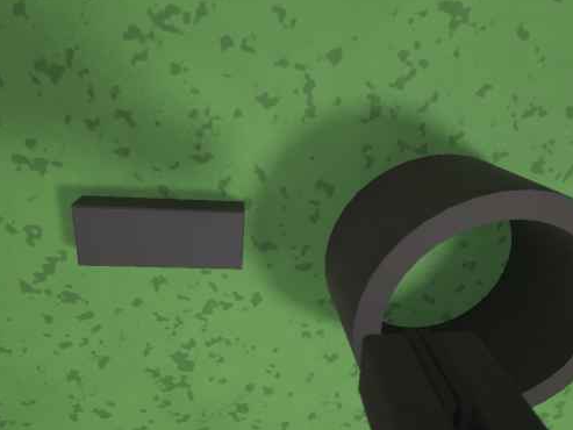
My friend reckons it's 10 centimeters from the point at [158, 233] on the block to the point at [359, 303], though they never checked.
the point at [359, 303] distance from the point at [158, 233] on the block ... 7.9 centimeters
